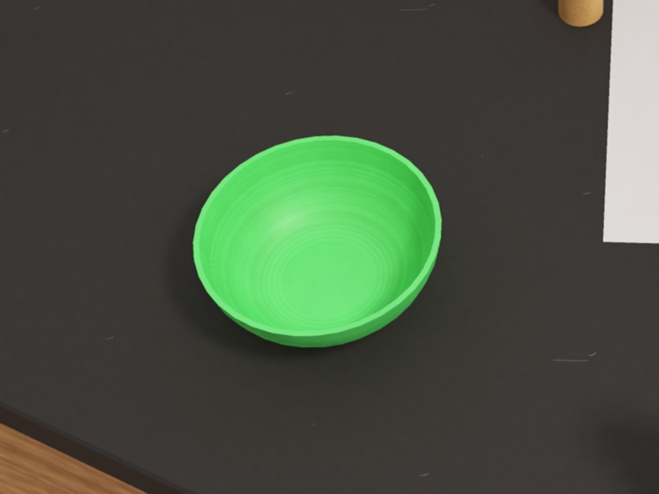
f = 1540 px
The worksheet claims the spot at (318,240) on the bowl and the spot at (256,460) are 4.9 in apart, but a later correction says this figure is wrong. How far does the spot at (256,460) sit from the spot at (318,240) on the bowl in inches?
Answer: Roughly 5.5 in
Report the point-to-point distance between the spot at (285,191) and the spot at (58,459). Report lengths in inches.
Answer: Roughly 44.9 in
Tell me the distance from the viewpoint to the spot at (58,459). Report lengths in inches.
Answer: Roughly 75.7 in
